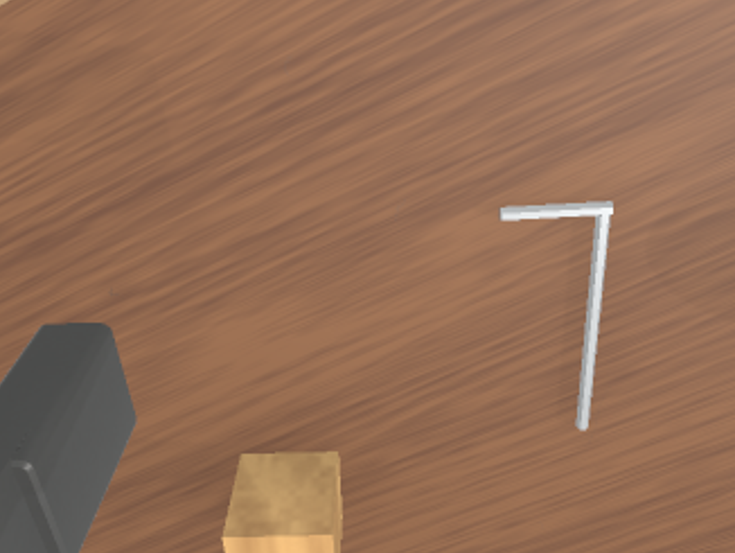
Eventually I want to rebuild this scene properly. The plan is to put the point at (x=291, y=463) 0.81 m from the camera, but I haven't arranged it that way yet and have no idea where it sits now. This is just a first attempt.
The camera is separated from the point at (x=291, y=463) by 0.19 m.
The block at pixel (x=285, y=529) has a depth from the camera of 0.17 m.
